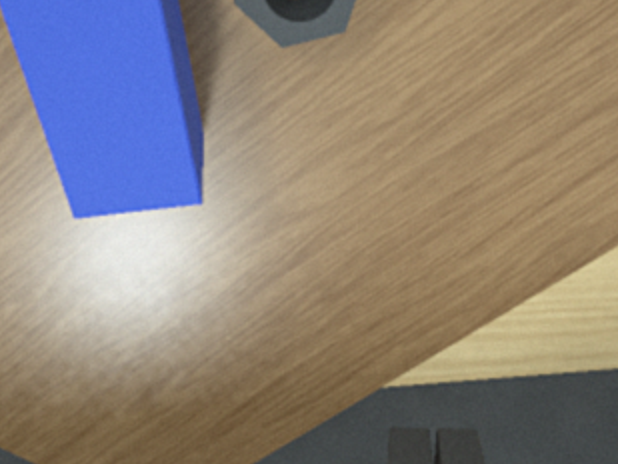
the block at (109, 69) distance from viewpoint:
0.22 m
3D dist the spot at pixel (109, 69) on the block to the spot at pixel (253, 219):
0.11 m
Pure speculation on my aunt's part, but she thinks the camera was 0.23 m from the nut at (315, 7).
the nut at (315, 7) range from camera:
0.25 m
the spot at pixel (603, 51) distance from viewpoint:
0.29 m
